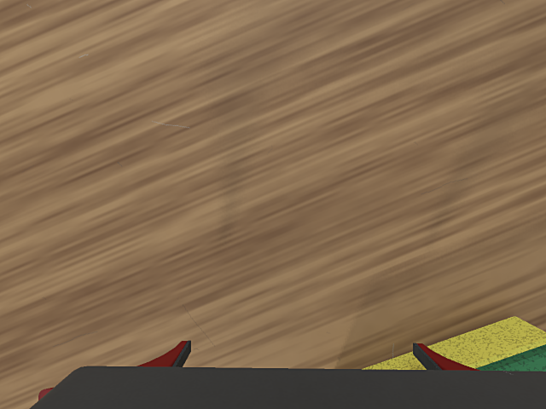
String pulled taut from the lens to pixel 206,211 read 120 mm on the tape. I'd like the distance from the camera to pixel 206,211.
120 mm
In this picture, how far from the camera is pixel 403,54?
117 mm
